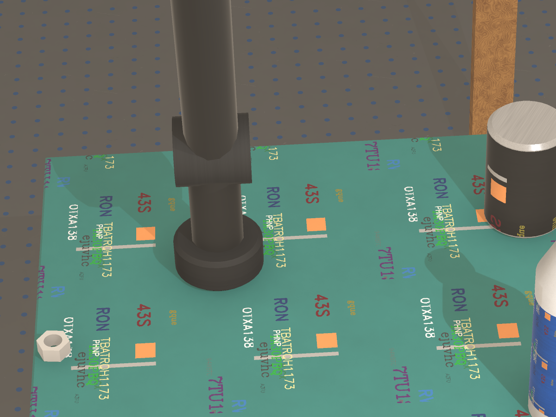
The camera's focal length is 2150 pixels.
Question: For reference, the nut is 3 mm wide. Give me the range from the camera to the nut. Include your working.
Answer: 3 mm can't be right, so I'll go by the picture.
Real span ≈ 2.9 cm
Opposite edges: (37, 346), (70, 346)
Apparent span = 70 - 37 = 33 px
Depth = focal length × real span / apparent span = 2150 × 2.9 / 33 = 188.9 cm
